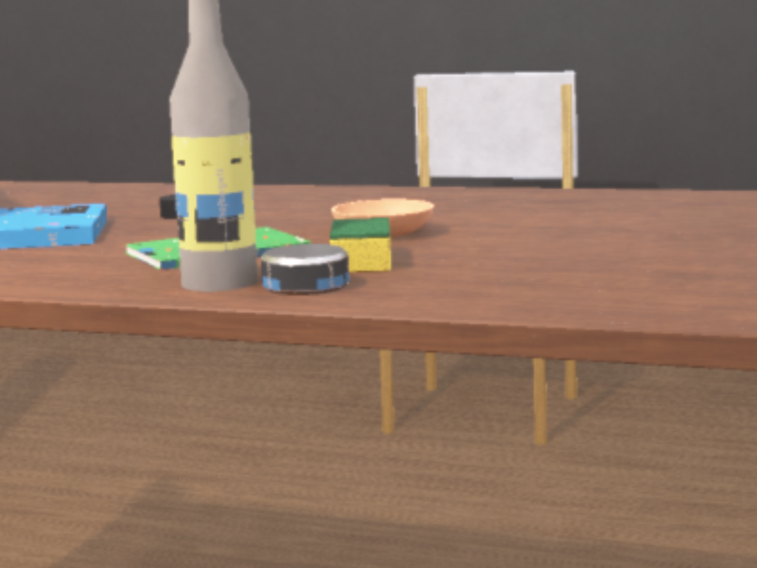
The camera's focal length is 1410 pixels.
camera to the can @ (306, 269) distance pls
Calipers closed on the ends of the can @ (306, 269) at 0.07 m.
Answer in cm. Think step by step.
Physical size = 7.0 cm (from the question)
Edge pixels: (262, 269), (347, 269)
Apparent size = 347 - 262 = 85 px
Depth = focal length * physical size / apparent size = 1410 * 7.0 / 85 = 116.1 cm
